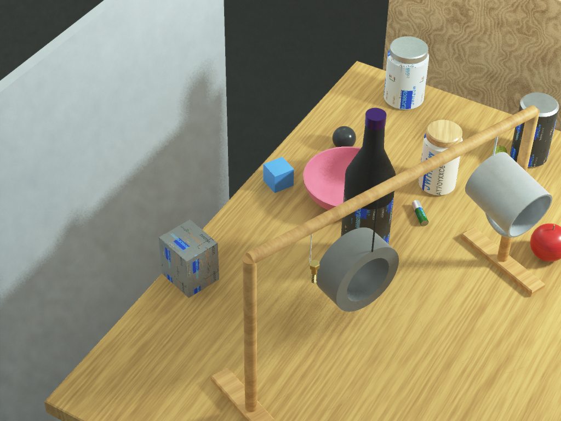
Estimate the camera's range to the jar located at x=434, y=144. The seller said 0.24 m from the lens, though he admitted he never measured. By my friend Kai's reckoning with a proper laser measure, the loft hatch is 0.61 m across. Roughly 1.84 m
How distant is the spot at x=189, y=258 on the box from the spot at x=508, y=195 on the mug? Roughly 0.48 m
